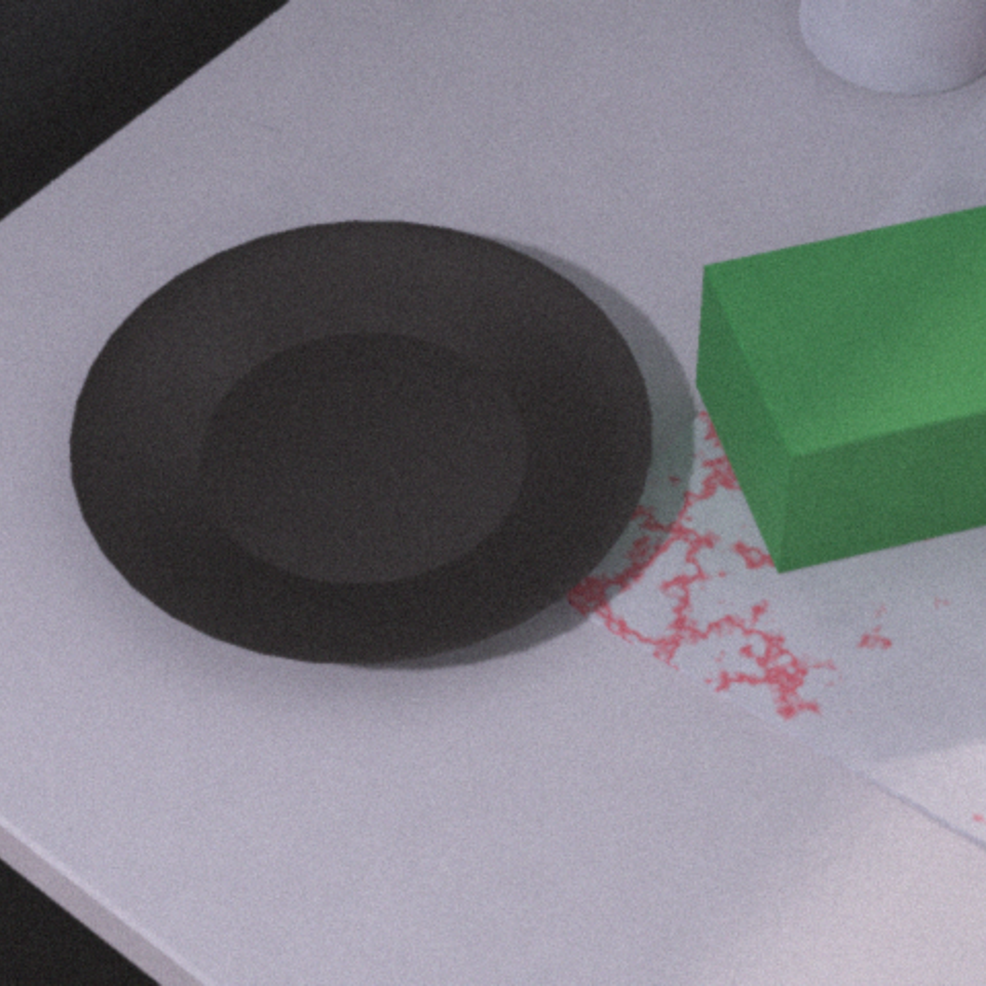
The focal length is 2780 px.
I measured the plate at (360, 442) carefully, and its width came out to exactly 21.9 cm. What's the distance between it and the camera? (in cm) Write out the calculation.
Actual size ≈ 21.9 cm (your figure)
Edges: (70, 442), (652, 442)
Size in the image = 652 - 70 = 582 px
Depth = focal length · actual size / size in the image = 2780 · 21.9 / 582 = 104.6 cm
